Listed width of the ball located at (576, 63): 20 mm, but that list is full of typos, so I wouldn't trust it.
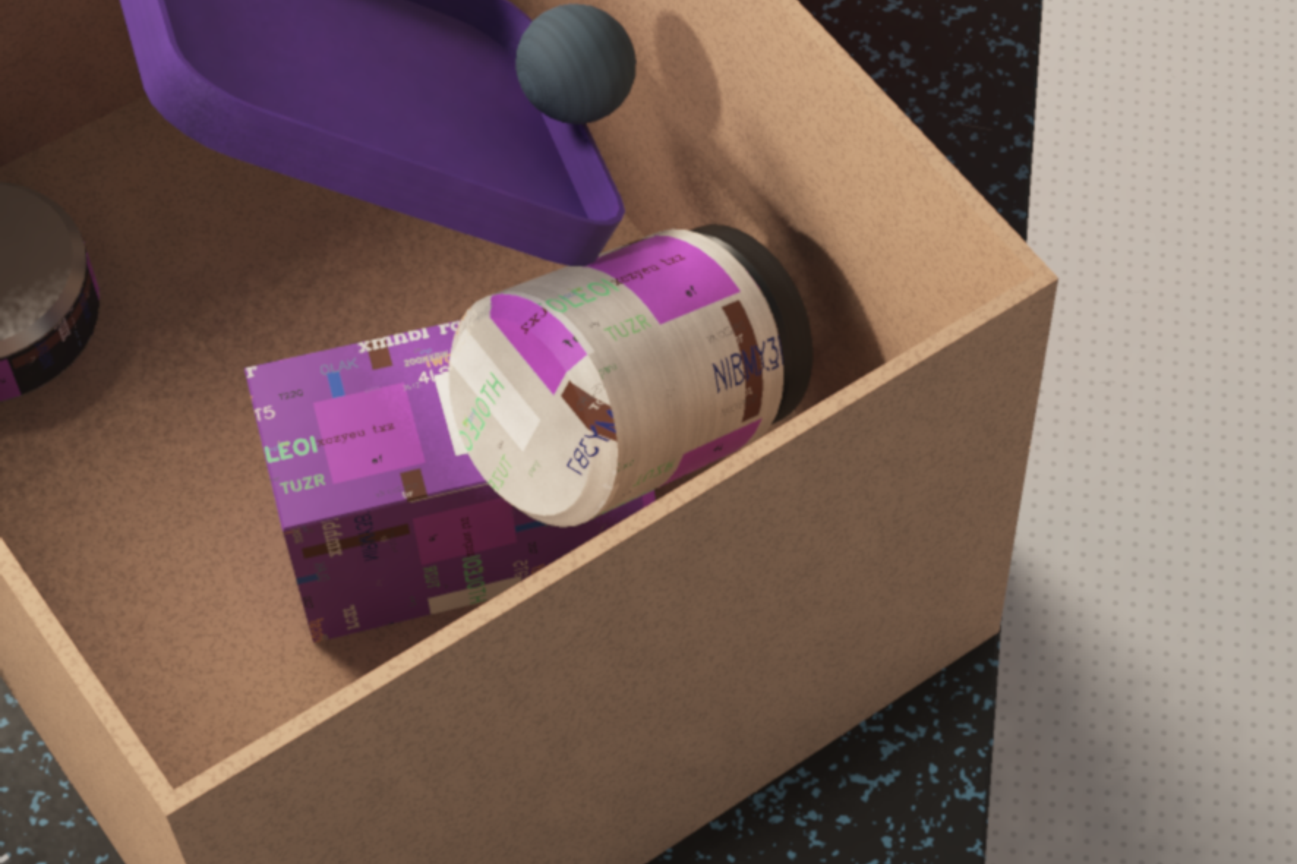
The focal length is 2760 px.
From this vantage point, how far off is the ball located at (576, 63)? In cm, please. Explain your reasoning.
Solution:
Real size ≈ 3.9 cm
Edges: (517, 63), (636, 63)
Size in pixels = 636 - 517 = 119 px
Depth = focal length * real size / size in pixels = 2760 * 3.9 / 119 = 90.5 cm
